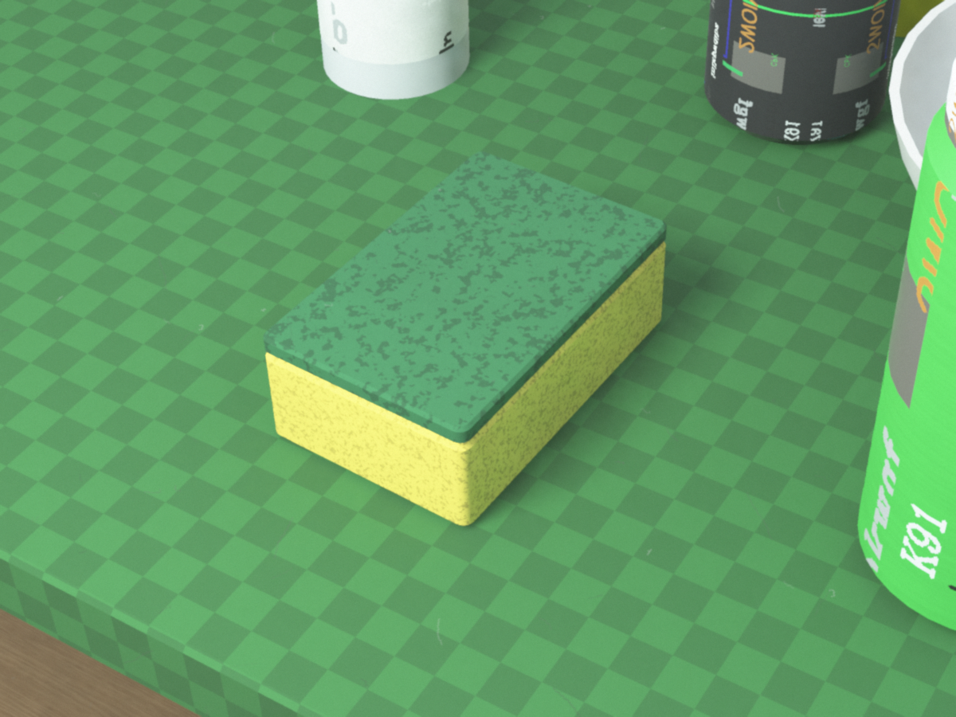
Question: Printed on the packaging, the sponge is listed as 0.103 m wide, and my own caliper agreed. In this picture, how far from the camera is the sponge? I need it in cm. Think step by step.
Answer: Actual size = 10.3 cm (your figure)
Endpoints: (374, 238), (569, 419)
Size in pixels = √((569 - 374)² + (419 - 238)²) = 266 px
Focal length ≈ 1740 px
Depth = focal length · actual size / size in pixels = 1740 · 10.3 / 266 = 67.4 cm
